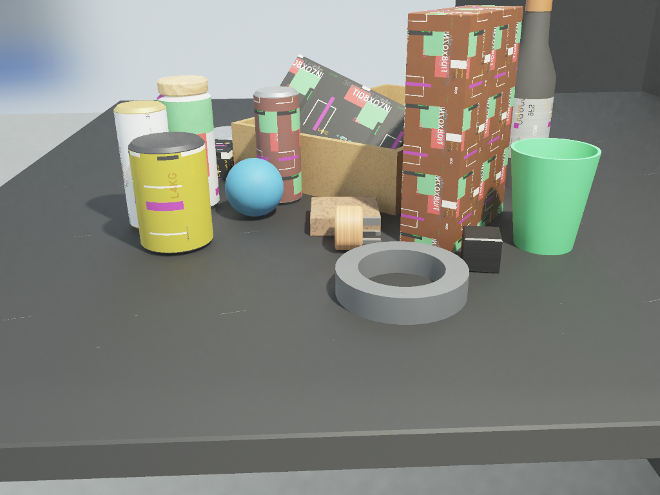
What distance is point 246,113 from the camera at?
roughly 127.8 centimeters
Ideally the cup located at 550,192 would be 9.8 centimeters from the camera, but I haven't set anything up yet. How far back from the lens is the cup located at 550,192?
roughly 60.4 centimeters
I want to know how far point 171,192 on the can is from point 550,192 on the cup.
roughly 35.8 centimeters
